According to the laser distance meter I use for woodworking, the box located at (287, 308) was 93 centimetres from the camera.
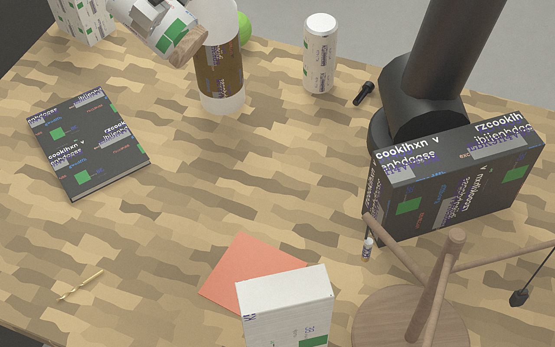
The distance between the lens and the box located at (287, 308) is 93 centimetres.
